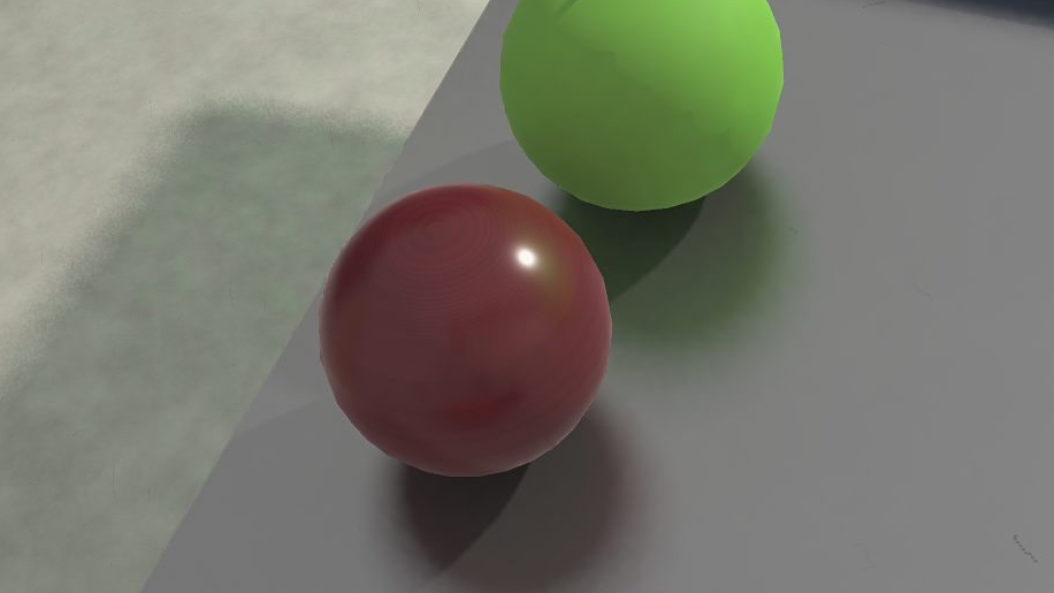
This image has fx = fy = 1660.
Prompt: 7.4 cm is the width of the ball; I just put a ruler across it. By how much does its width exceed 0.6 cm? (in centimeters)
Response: 6.8 cm.

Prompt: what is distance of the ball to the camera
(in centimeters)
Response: About 39.7 cm.

